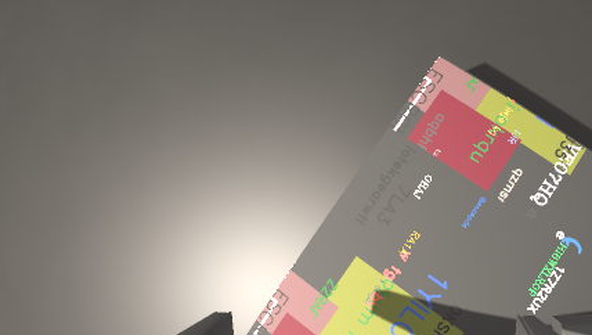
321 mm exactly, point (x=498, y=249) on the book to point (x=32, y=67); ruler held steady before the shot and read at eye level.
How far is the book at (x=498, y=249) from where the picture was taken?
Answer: approx. 184 mm
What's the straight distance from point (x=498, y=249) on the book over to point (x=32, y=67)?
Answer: 321 mm
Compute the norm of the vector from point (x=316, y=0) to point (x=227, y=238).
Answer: approx. 130 mm
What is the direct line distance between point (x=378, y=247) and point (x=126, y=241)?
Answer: approx. 150 mm
